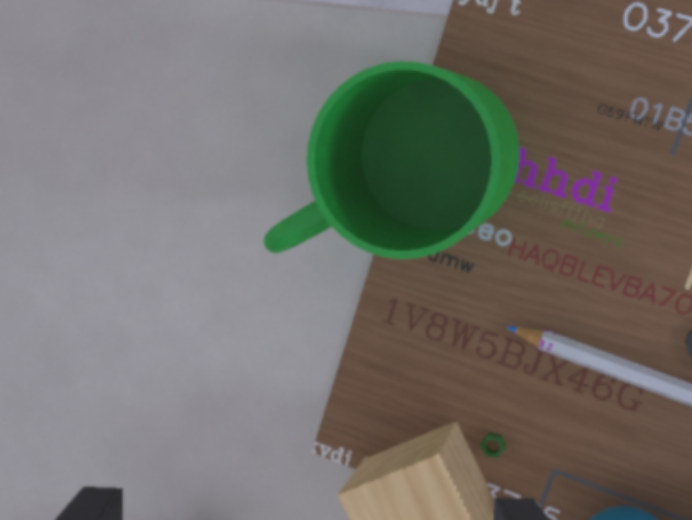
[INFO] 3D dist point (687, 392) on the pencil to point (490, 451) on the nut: 8.8 centimeters.
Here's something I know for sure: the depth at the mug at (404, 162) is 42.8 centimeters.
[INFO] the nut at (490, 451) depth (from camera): 43.6 centimeters.
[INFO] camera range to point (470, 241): 42.9 centimeters.
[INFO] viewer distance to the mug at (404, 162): 42.8 centimeters.
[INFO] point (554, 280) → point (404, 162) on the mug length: 7.9 centimeters.
